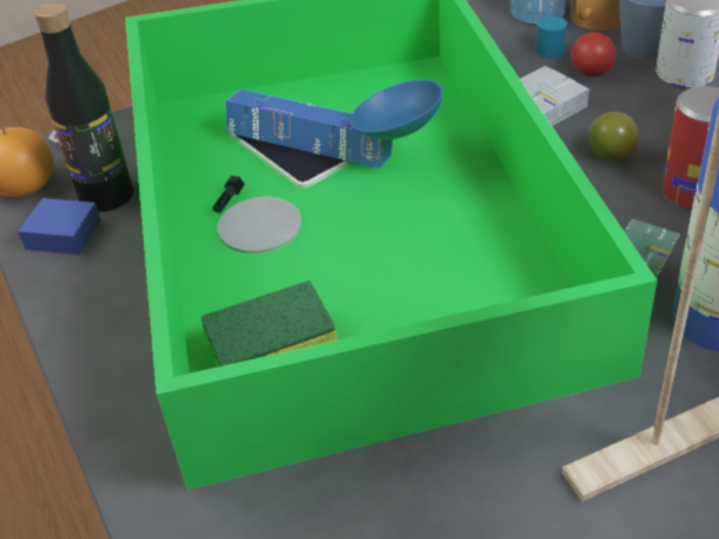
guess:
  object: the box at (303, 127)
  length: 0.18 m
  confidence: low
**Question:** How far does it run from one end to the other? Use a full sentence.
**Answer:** Along its longest axis, the box at (303, 127) measures 0.202 m.

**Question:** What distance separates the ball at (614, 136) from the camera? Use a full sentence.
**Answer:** The z-distance from the camera to the ball at (614, 136) is 1.061 m.

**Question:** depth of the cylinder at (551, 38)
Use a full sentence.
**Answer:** Seen from the camera, the cylinder at (551, 38) lies at a depth of 1.259 m.

